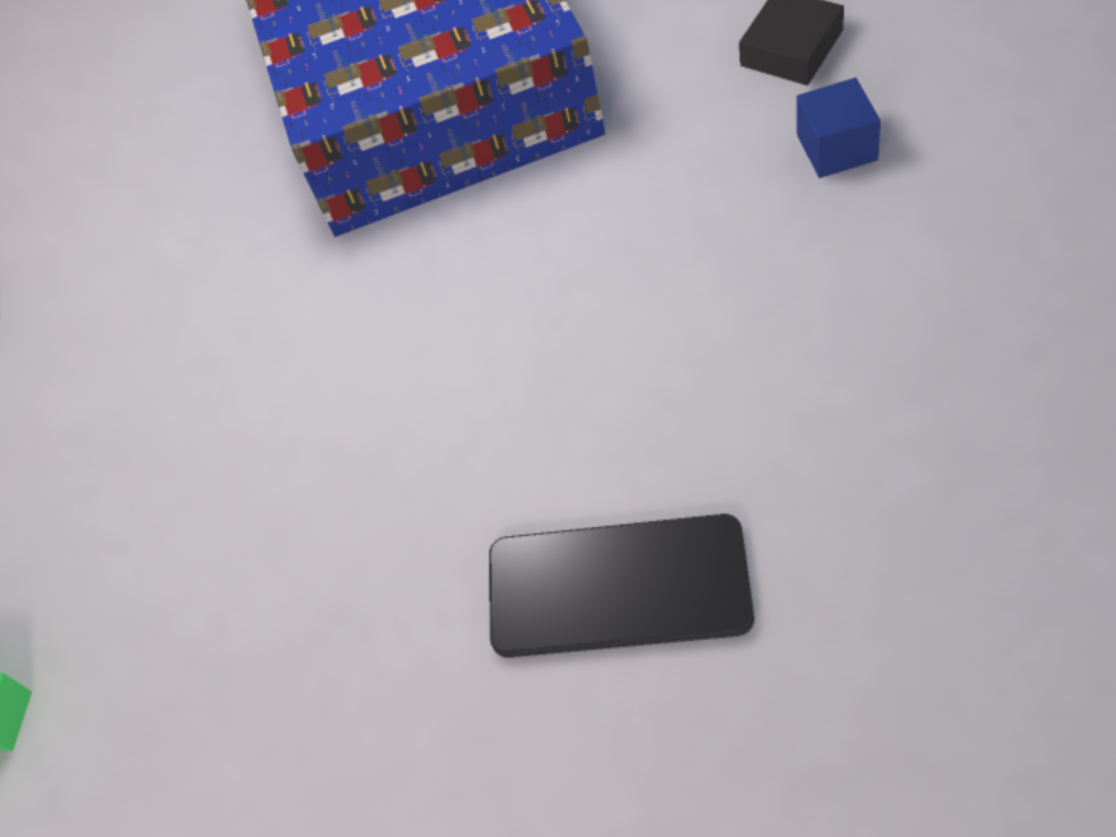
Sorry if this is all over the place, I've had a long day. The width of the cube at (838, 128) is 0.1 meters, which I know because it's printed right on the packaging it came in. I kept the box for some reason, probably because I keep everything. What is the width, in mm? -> 100 millimetres
